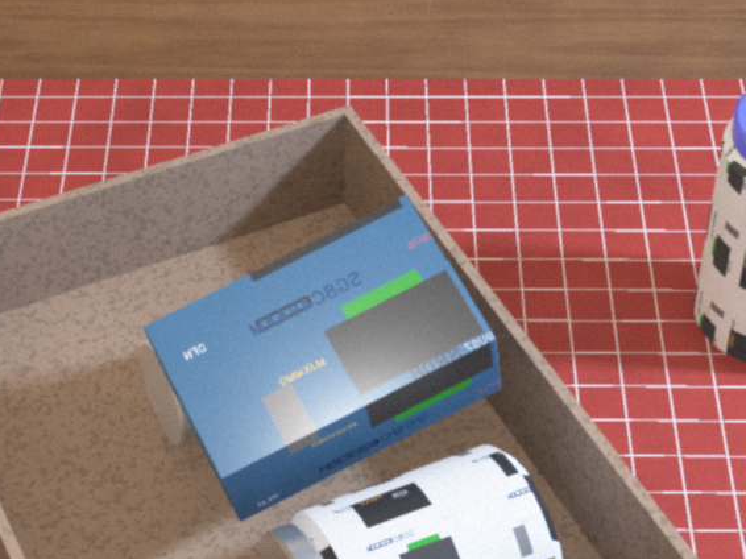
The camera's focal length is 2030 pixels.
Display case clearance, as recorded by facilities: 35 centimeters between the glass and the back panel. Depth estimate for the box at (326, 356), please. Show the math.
Actual size ≈ 15.2 cm
Edge pixels: (190, 425), (462, 286)
Size in the image = √((462 - 190)² + (425 - 286)²) = 305 px
Depth = focal length · actual size / size in the image = 2030 · 15.2 / 305 = 101.2 cm
